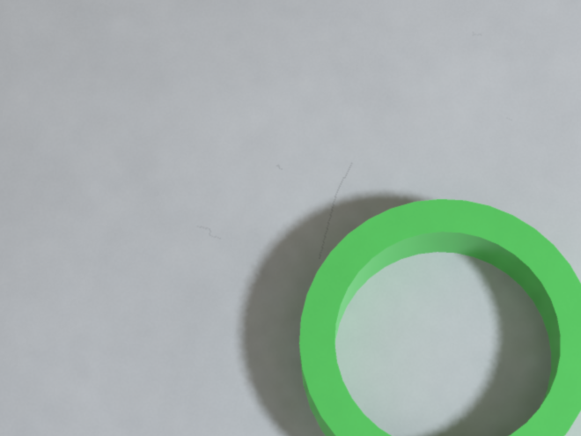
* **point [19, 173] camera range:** 597mm
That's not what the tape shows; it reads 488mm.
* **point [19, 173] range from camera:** 488mm
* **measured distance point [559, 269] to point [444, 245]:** 35mm
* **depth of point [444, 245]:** 471mm
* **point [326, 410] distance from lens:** 444mm
